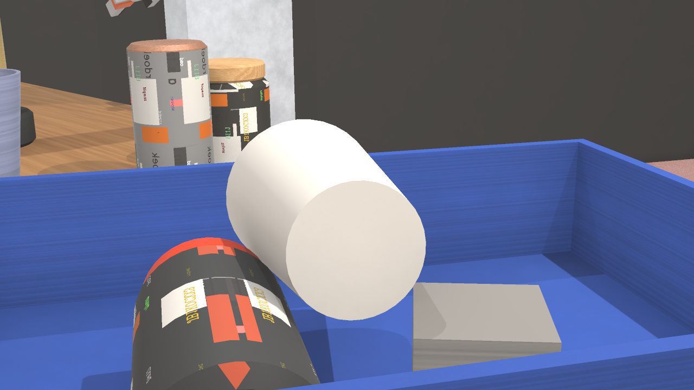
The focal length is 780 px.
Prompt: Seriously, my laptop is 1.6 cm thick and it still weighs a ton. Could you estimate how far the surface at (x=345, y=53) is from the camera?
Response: around 301.6 cm

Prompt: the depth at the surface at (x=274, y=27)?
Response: around 203 cm

